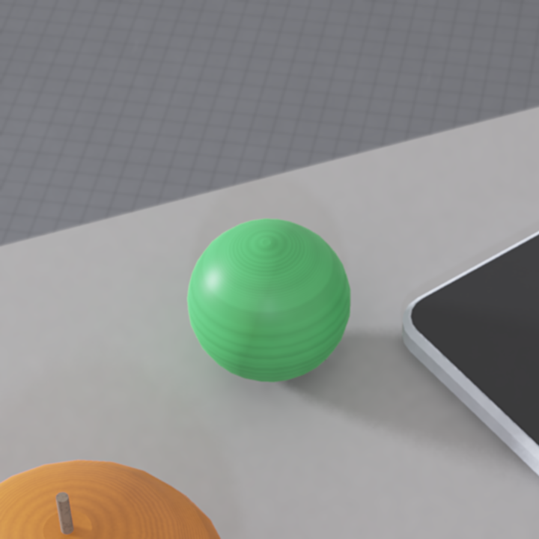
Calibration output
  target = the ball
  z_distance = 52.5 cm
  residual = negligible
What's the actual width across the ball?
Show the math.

Distance from the camera ≈ 52.5 cm (your figure)
Opposite edges: (211, 242), (327, 358)
Apparent size = √((327 - 211)² + (358 - 242)²) = 164 px
Focal length ≈ 2180 px
Actual size = distance from the camera · apparent size / focal length = 52.5 · 164 / 2180 = 3.9 cm
